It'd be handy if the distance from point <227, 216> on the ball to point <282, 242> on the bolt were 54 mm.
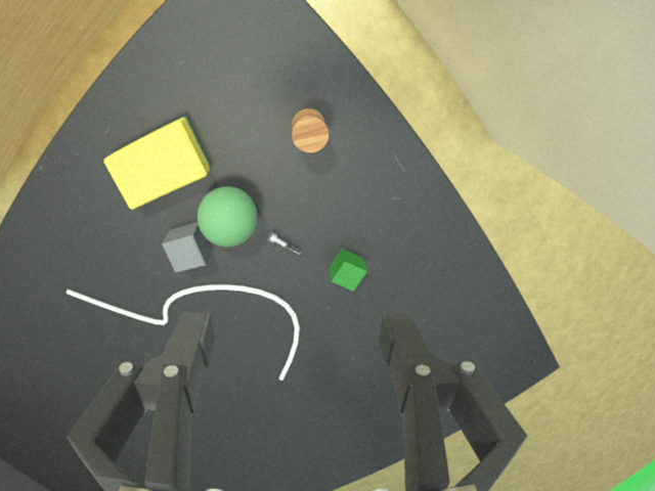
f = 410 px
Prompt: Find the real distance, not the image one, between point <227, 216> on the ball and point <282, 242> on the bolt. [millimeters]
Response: approx. 82 mm

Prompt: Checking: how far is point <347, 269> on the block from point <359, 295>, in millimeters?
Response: approx. 61 mm

